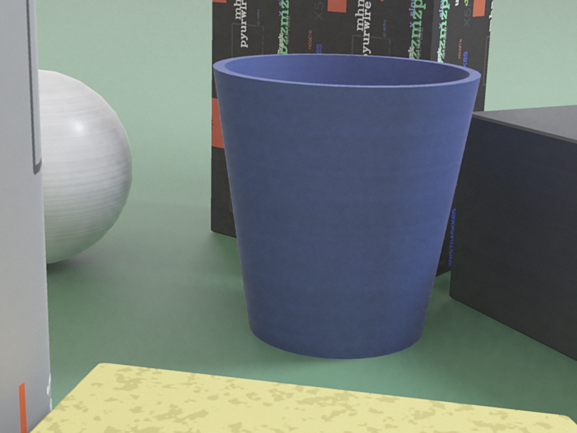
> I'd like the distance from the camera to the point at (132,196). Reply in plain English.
17.4 in, roughly.
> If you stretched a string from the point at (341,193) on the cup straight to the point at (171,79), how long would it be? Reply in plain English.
Just about 22.8 in.
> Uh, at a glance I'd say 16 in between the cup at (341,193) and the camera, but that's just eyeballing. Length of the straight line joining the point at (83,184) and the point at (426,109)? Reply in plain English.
Around 4.8 in.
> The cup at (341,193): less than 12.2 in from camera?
Yes
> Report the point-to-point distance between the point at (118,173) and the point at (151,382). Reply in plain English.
The distance is about 5.9 in.
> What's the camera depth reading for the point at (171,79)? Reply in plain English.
Approximately 32 in.
